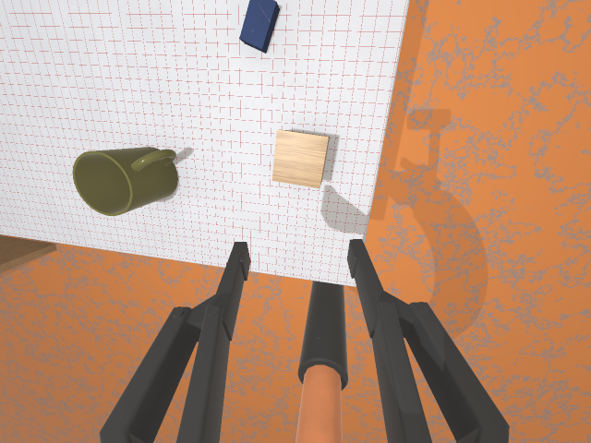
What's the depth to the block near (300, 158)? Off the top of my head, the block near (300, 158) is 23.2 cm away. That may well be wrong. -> roughly 26.9 cm
